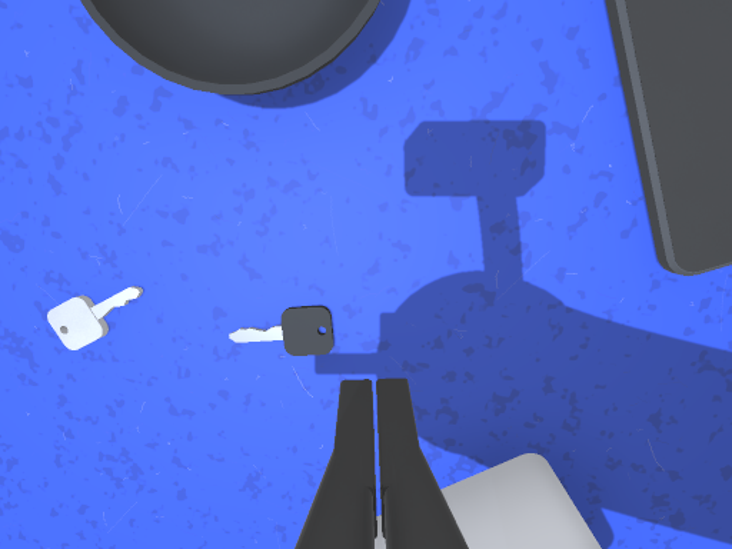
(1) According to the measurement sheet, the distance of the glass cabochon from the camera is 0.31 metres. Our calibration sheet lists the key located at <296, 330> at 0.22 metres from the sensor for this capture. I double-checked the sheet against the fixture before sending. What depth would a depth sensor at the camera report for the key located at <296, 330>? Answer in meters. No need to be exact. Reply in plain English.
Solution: That's 0.22 metres.
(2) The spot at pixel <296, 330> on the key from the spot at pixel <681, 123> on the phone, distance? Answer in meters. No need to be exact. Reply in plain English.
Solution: Straight line: 0.23 metres.
